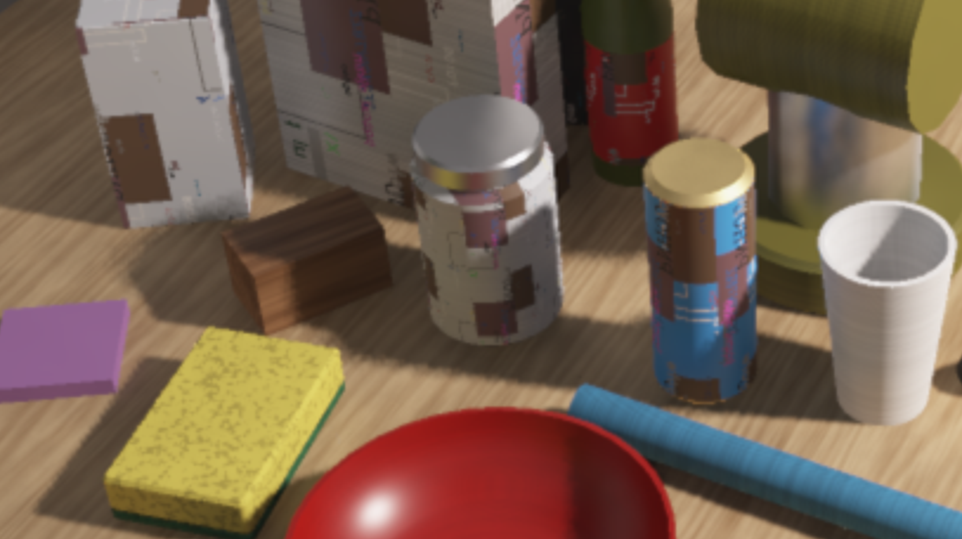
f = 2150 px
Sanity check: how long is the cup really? Looks like 11.1 cm.
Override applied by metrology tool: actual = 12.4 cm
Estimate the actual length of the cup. It's 12.4 cm long.
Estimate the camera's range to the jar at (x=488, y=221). 119.8 cm.
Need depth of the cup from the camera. The depth is 114.6 cm.
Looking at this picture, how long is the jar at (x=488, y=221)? It's 14.4 cm long.
